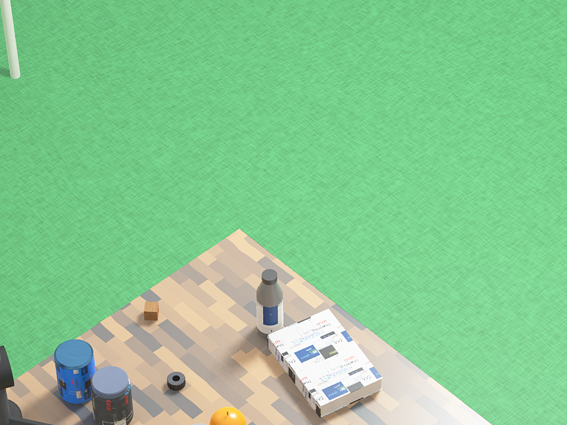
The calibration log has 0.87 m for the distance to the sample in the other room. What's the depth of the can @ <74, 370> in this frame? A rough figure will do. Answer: 3.4 m
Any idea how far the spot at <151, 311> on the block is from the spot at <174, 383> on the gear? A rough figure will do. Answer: 0.2 m
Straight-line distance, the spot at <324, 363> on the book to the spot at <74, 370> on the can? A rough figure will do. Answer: 0.5 m
